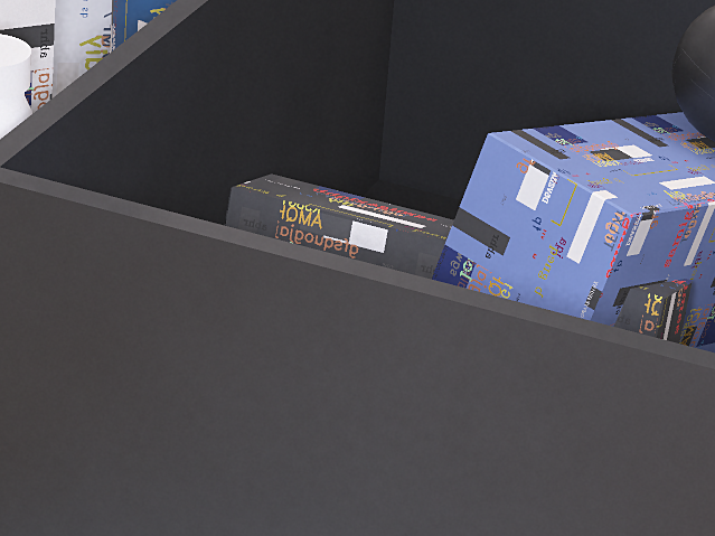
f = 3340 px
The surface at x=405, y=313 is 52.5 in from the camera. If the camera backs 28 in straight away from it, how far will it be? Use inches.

Going by the figure you gave, it's 80.5 in.

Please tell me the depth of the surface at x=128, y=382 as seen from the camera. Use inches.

55.2 in from the camera.

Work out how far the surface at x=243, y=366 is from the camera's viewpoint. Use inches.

54.1 in from the camera.

